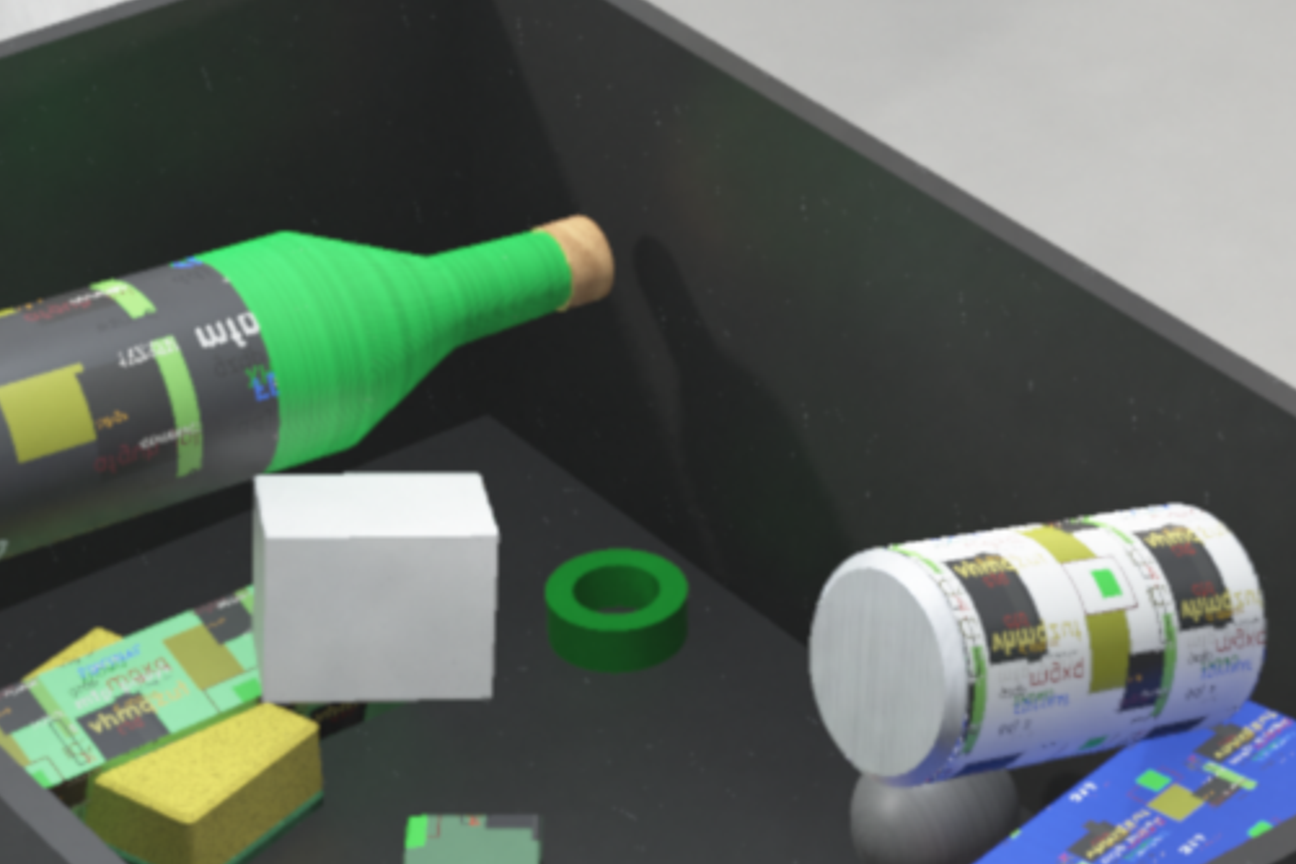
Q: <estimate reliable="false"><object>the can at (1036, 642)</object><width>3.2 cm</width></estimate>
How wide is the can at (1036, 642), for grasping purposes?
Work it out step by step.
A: Depth ≈ 113.6 cm
Edge pixels: (1015, 530), (1060, 755)
Size in pixels = √((1060 − 1015)² + (755 − 530)²) = 229 px
Focal length ≈ 4080 px
Physical size = depth × size in pixels / focal length = 113.6 × 229 / 4080 = 6.4 cm
